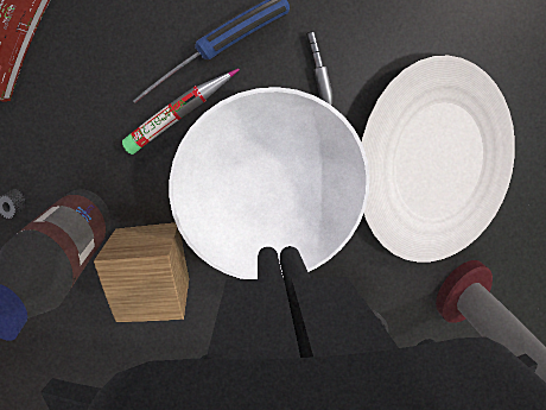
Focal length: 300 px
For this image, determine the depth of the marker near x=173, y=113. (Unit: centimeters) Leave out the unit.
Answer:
20.6
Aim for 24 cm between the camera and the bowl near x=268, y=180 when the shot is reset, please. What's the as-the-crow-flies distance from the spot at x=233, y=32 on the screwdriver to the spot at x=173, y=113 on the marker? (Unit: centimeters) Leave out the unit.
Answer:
7.3
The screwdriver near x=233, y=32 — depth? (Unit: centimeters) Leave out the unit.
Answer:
18.9
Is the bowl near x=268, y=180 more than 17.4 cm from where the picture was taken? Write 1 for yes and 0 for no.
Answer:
1
